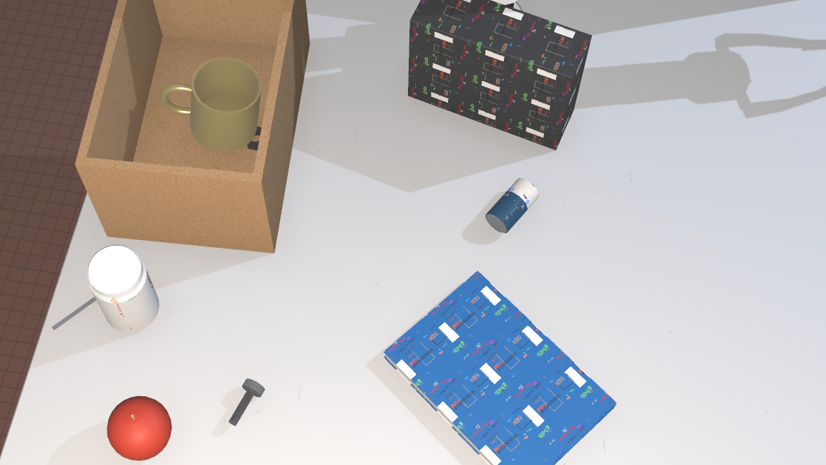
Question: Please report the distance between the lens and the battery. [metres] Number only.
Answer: 1.43

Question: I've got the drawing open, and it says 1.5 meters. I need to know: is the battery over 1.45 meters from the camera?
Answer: Yes

